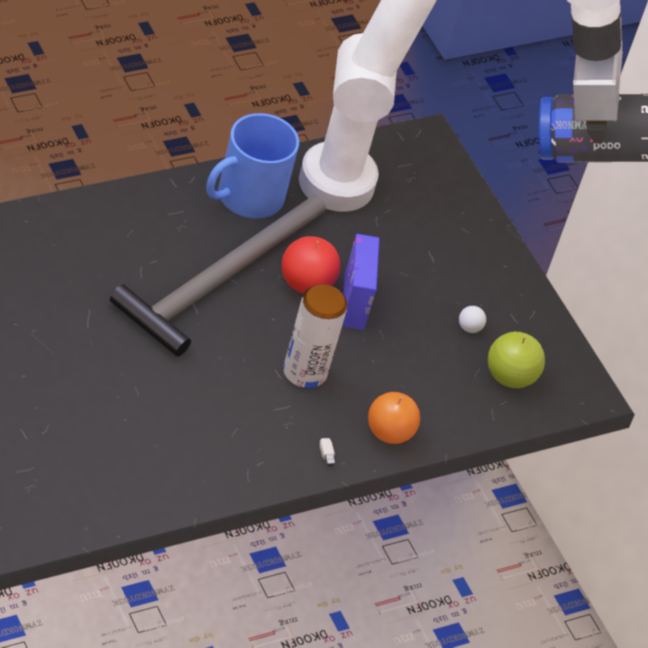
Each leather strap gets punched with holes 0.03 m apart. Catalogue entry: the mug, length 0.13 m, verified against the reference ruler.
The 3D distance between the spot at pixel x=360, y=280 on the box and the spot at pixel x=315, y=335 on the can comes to 0.13 m.
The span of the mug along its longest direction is 0.13 m.
